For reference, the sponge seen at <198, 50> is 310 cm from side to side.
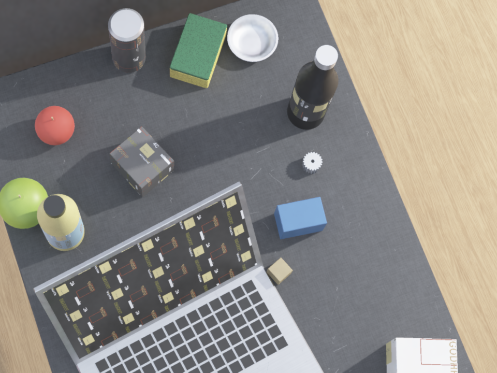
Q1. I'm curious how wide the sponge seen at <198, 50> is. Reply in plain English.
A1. About 7 cm, going by the photo. Is 310 cm a typo?

